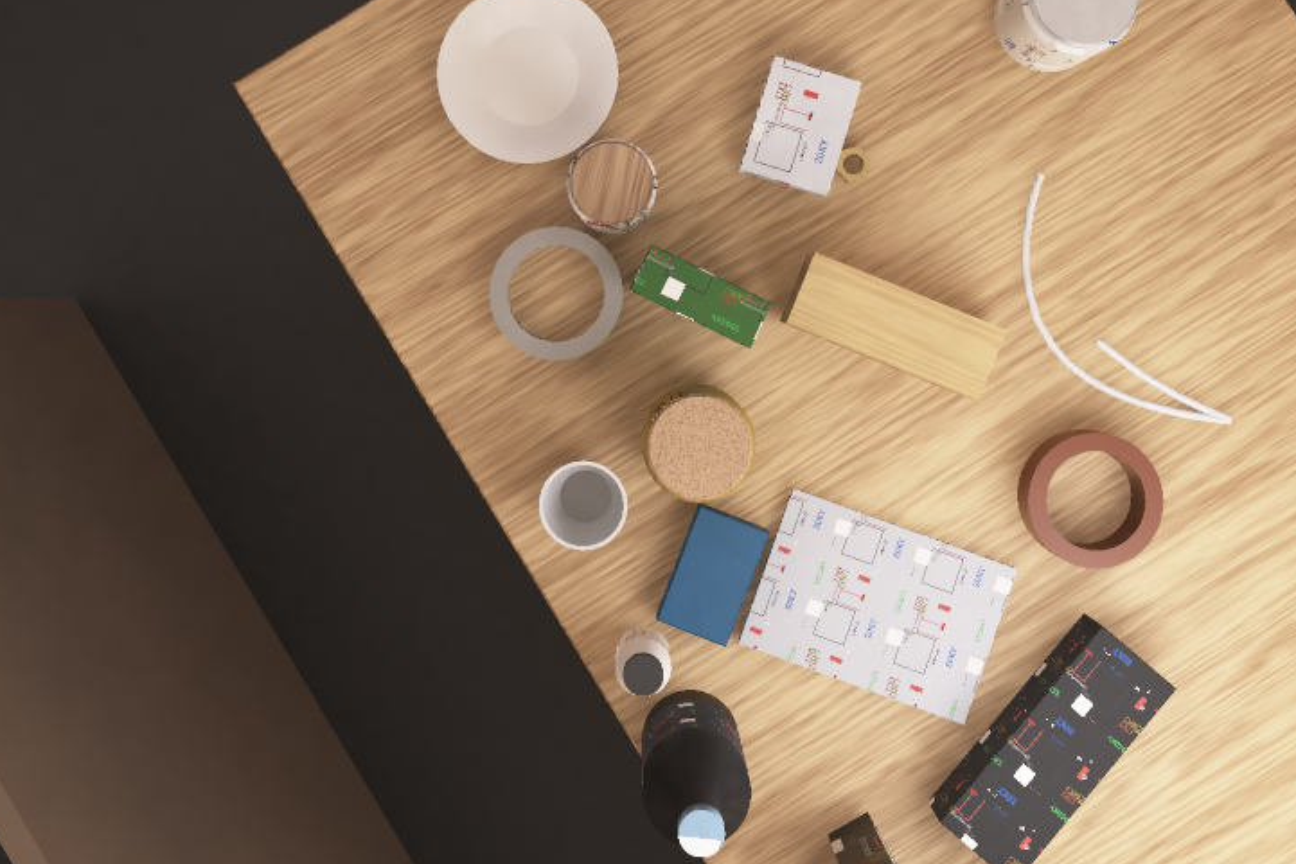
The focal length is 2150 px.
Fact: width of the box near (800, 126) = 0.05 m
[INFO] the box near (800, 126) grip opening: 0.05 m
